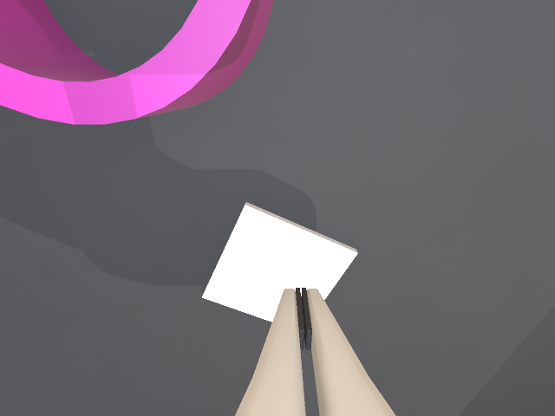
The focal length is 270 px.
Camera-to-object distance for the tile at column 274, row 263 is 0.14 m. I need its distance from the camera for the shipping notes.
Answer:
0.14 m.
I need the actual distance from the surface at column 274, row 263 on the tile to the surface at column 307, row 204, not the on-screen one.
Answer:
0.036 m.
